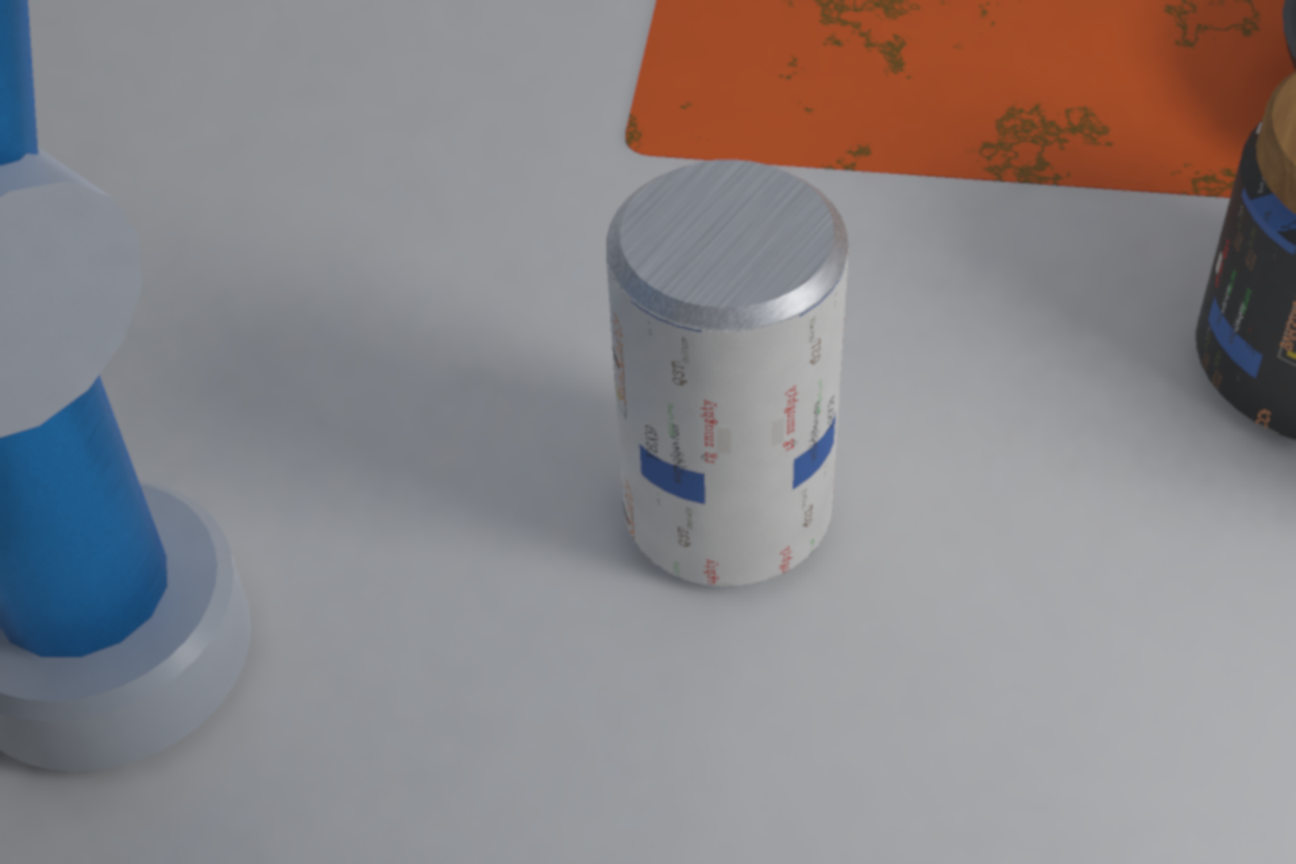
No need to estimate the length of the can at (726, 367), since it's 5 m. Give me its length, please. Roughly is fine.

It looks closer to 5in, so I'd double-check that 5 m.

